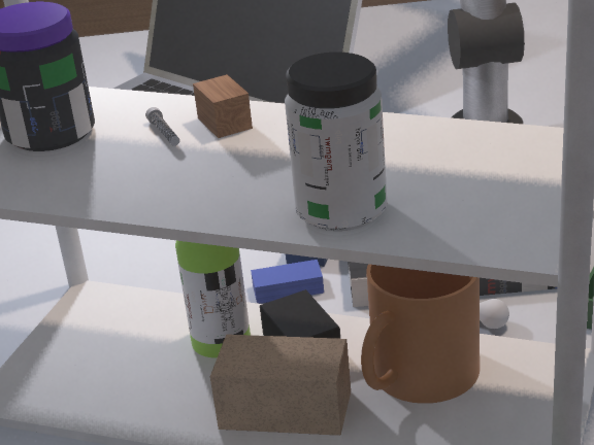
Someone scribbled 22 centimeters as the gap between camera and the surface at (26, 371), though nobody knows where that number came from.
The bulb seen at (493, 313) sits 106 centimeters from the camera.
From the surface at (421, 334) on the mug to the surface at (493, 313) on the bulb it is 14 centimeters.
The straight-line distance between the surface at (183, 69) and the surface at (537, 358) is 70 centimeters.
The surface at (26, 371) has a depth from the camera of 107 centimeters.
